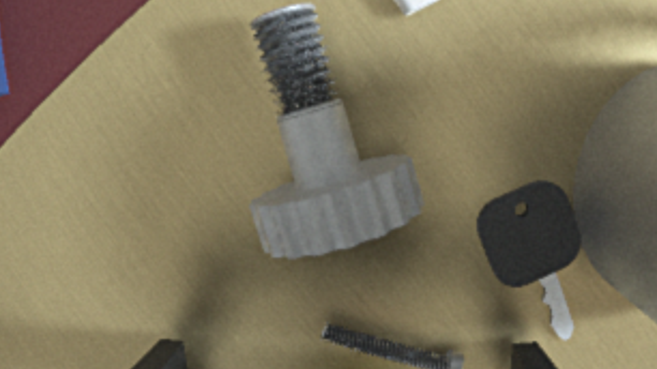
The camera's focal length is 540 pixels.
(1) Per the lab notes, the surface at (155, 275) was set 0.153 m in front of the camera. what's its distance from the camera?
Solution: 0.153 m
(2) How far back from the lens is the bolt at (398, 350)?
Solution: 0.144 m
